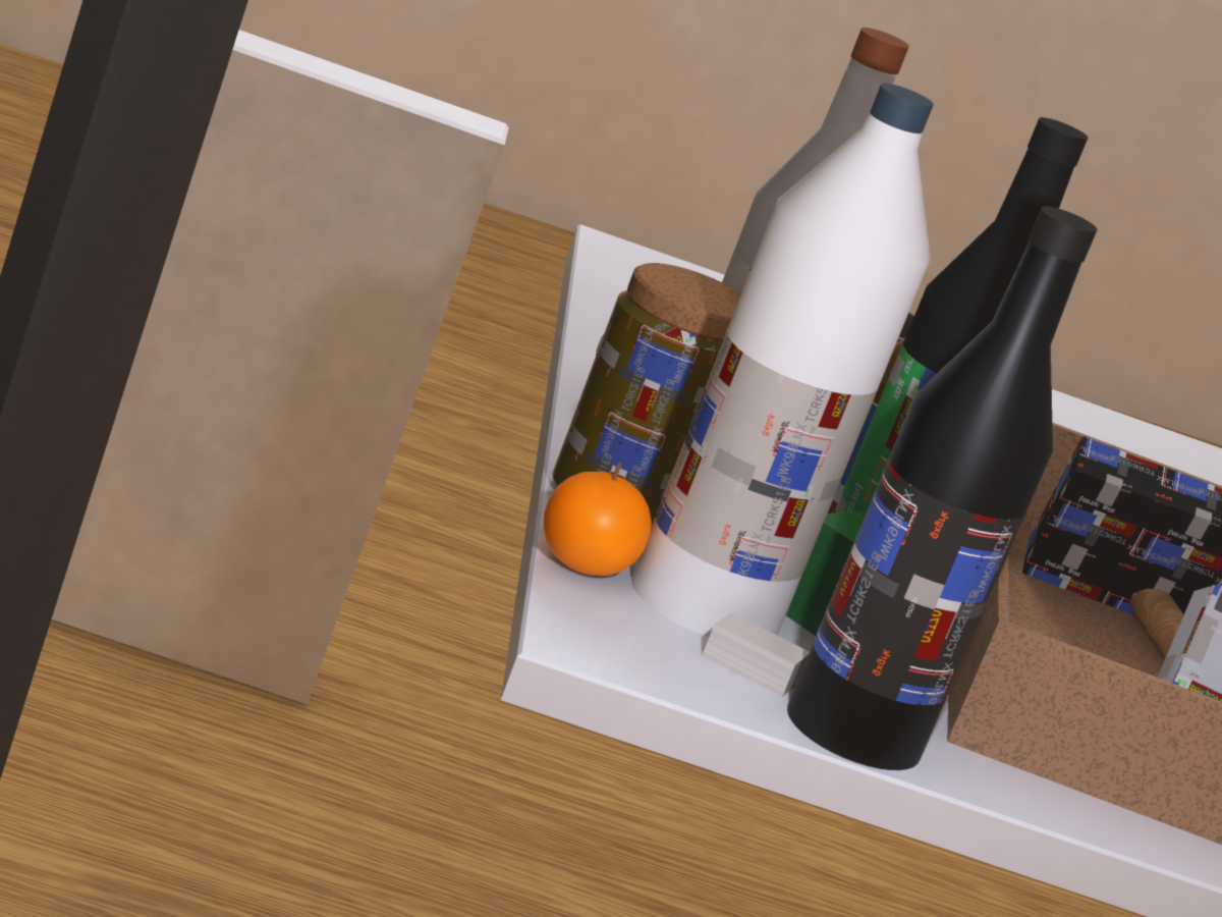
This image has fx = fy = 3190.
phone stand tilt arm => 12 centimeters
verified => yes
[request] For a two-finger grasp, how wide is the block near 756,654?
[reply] 3 centimeters
